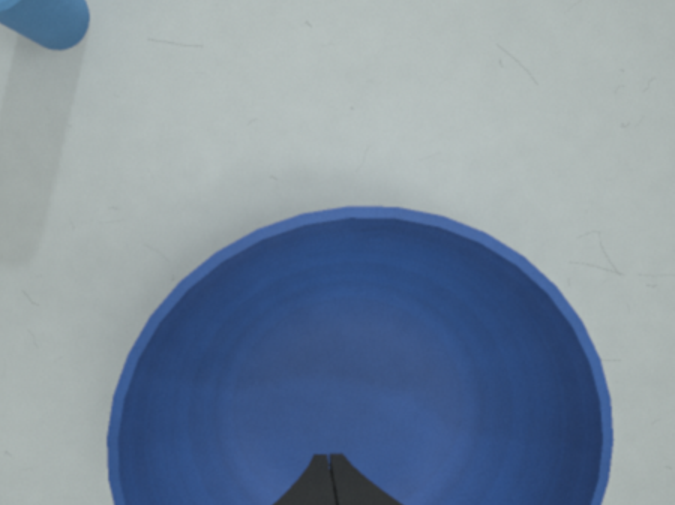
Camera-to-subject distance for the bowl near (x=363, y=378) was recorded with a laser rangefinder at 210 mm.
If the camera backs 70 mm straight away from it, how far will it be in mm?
280 mm
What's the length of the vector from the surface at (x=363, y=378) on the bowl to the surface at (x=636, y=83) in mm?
About 158 mm
